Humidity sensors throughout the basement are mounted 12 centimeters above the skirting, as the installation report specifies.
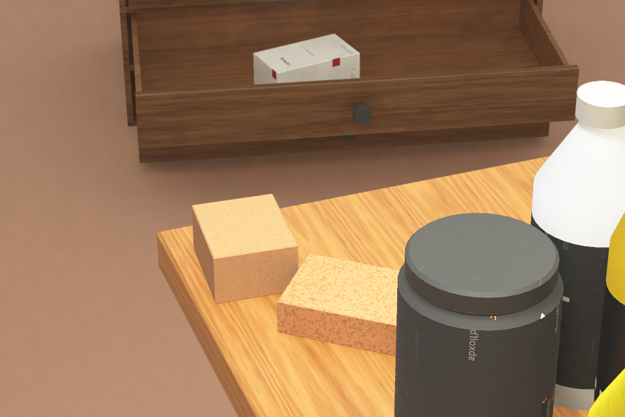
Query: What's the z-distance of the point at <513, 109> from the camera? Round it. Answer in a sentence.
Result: Along the camera's viewing axis, the point at <513, 109> is 242 centimeters out.
